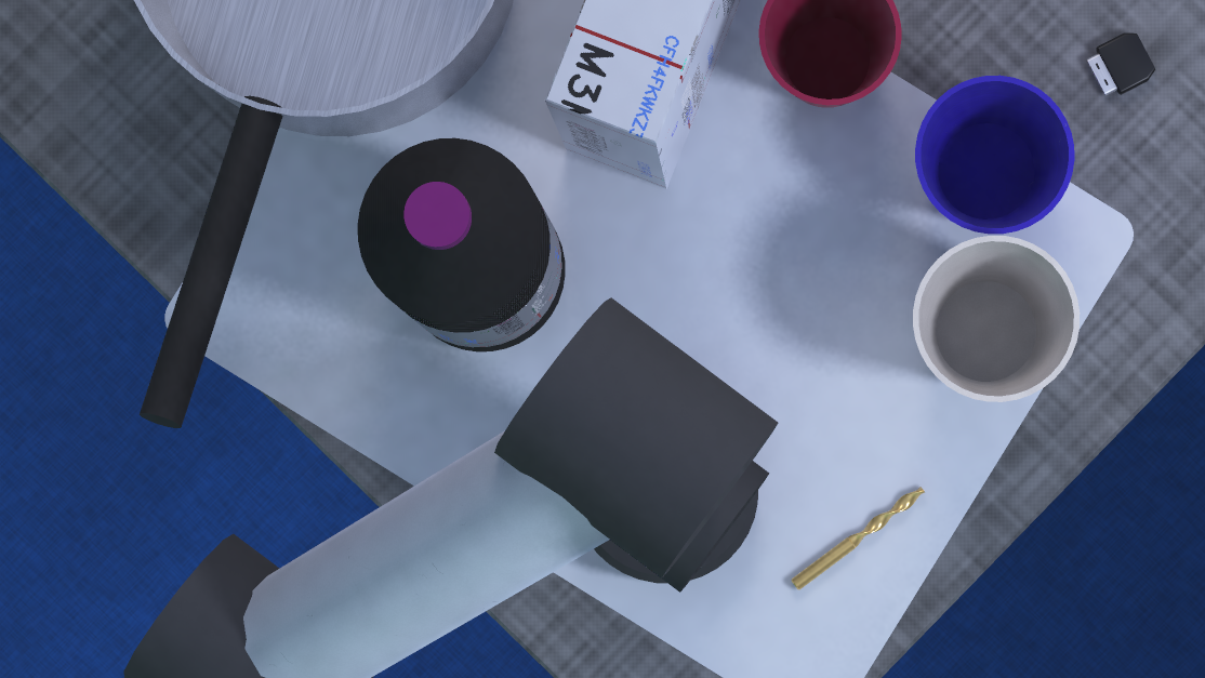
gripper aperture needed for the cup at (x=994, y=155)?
0.08 m

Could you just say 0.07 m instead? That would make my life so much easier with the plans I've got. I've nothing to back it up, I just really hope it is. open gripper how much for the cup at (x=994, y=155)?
0.08 m

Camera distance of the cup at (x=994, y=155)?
2.2 m

